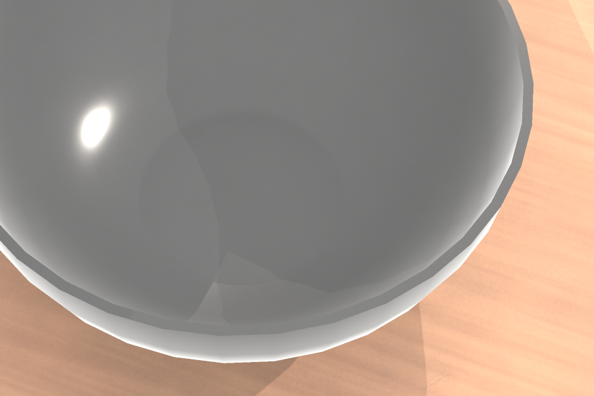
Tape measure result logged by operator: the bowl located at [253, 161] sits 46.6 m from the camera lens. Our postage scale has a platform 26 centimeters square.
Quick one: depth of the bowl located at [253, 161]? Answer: Roughly 46.6 centimeters. The 46.6 m figure must have the wrong number or unit.
